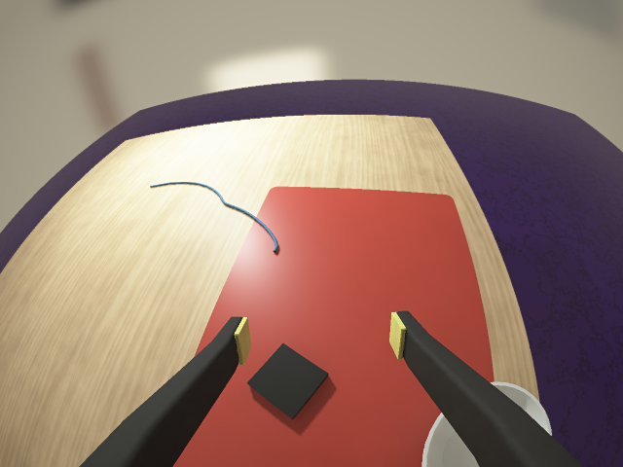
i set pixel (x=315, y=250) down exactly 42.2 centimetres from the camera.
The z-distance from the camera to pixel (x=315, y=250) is 42.2 centimetres.
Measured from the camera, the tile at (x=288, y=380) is 26.8 centimetres away.
